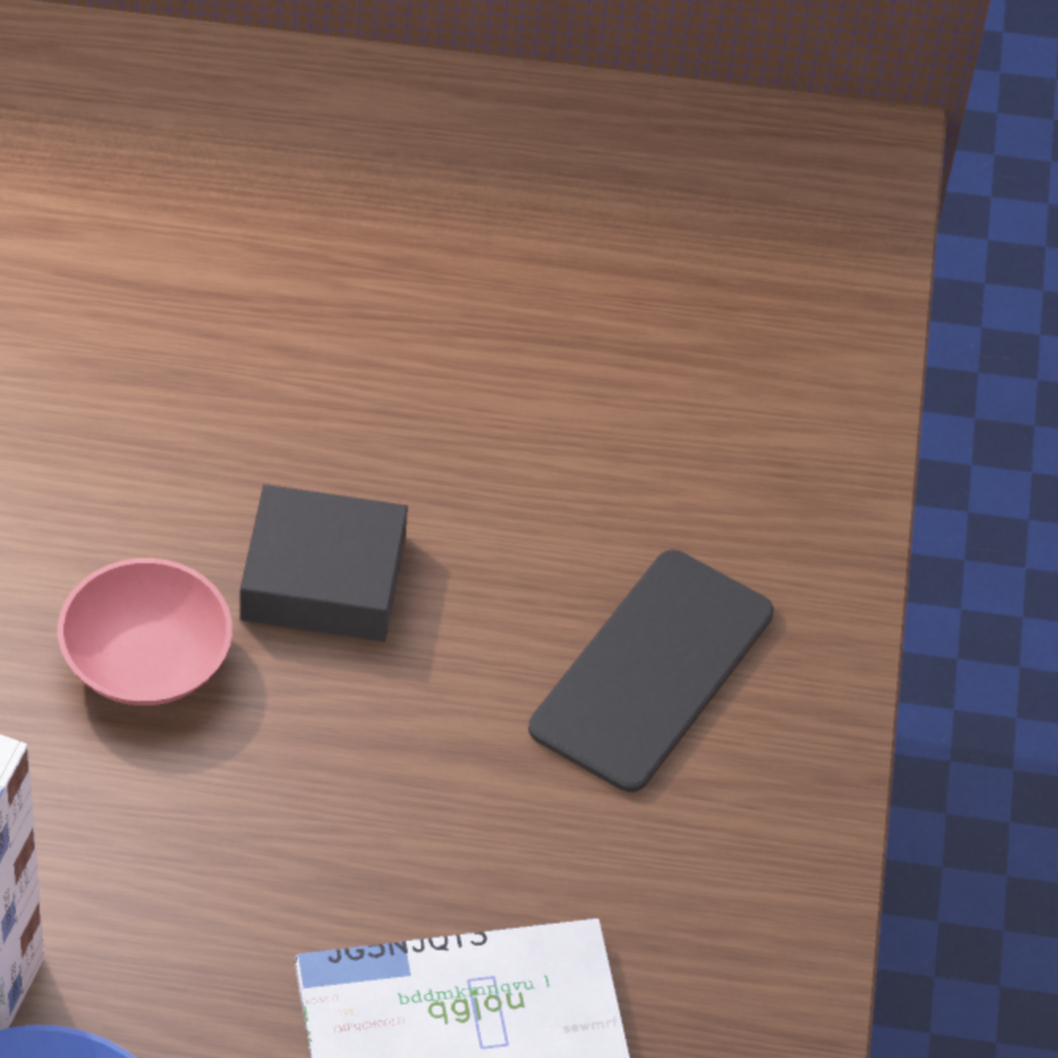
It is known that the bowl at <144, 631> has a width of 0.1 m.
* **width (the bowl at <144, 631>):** 0.1 m
